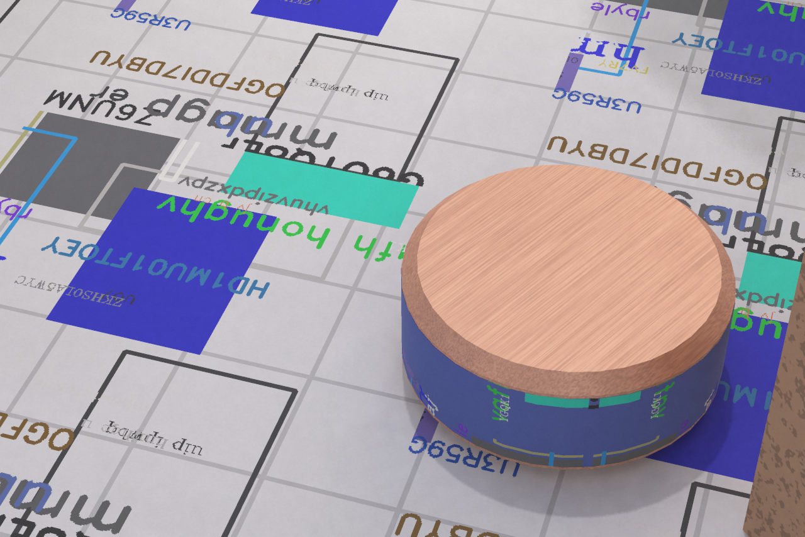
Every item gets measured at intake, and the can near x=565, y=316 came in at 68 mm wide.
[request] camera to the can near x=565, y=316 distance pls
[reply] ~331 mm
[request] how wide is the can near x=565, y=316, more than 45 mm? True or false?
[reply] true
